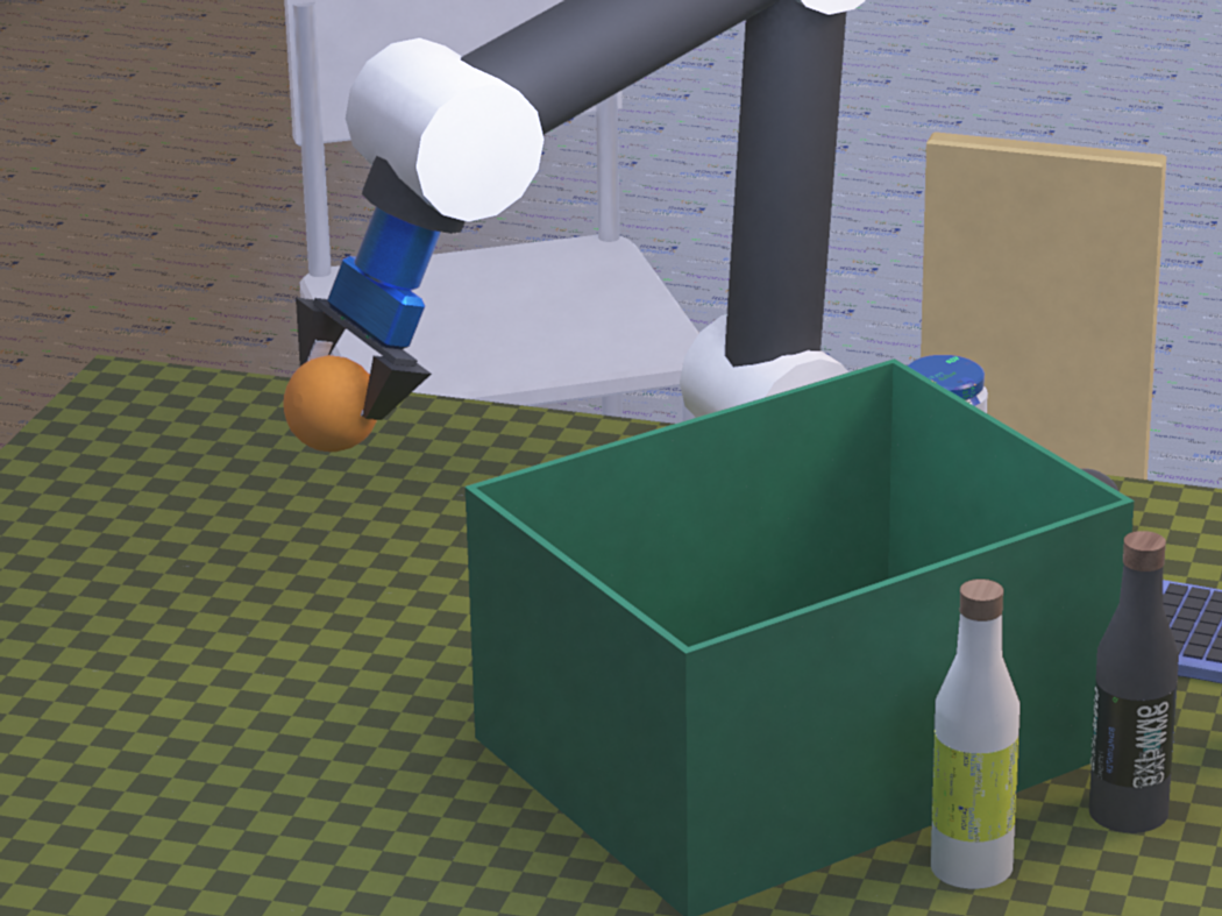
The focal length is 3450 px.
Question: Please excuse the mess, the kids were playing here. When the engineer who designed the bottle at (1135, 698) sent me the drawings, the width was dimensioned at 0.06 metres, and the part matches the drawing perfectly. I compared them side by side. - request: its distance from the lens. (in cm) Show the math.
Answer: True size = 6.0 cm (your figure)
Edge pixels: (1095, 679), (1176, 684)
Apparent size = sqrt((1176 - 1095)**2 + (684 - 679)**2) = 81 px
Distance = focal length * true size / apparent size = 3450 * 6.0 / 81 = 255.6 cm
